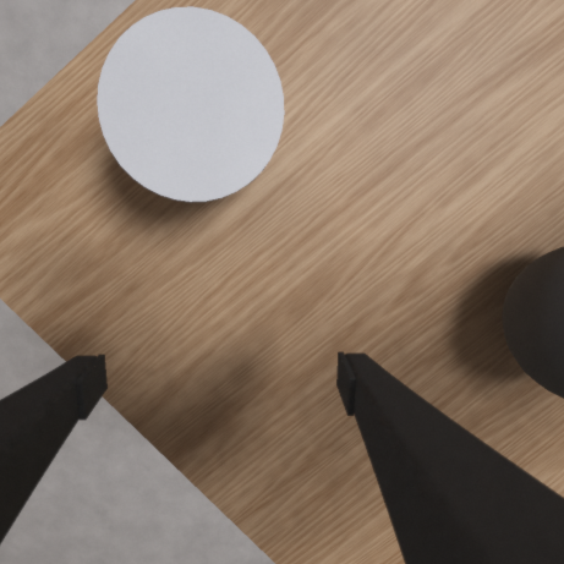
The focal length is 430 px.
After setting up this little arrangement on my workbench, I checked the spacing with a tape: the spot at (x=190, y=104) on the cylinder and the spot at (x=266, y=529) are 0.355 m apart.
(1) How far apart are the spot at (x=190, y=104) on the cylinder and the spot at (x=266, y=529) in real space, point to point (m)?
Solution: 0.355 m.
